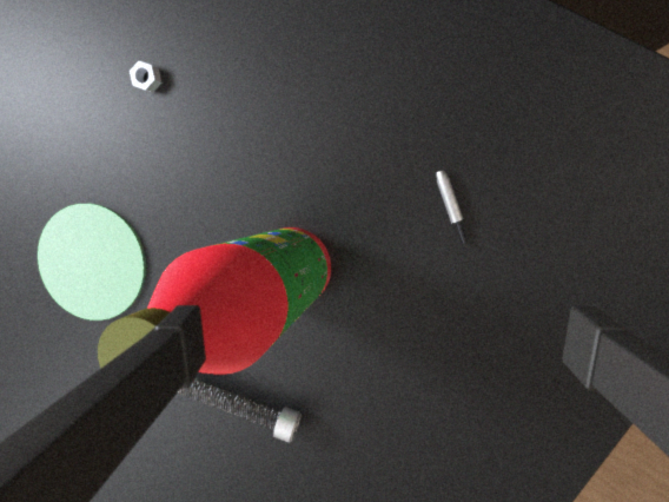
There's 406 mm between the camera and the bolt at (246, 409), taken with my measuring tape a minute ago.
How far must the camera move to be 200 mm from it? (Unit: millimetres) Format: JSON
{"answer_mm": 206}
